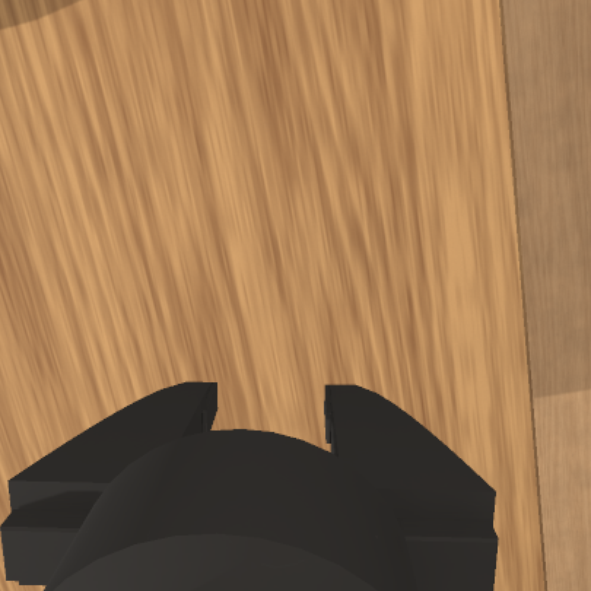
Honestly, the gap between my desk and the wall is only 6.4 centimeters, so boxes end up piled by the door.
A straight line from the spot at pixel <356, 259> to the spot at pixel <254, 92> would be 7.2 centimeters long.
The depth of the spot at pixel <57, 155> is 21.3 centimeters.
